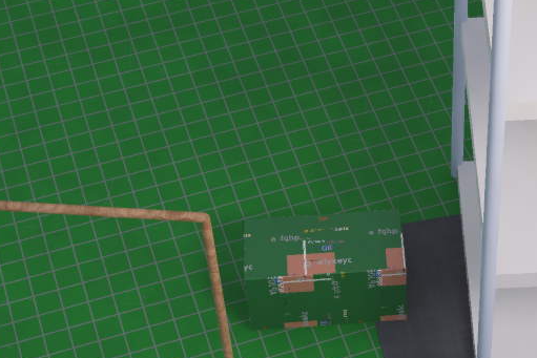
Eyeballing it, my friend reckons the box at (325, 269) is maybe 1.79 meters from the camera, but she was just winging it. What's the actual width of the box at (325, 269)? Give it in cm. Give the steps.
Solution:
Depth ≈ 133.0 cm
Edges: (243, 275), (405, 264)
Apparent size = √((405 - 243)² + (275 - 264)²) = 162 px
Focal length ≈ 1560 px
Real size = depth × apparent size / focal length = 133.0 × 162 / 1560 = 13.8 cm
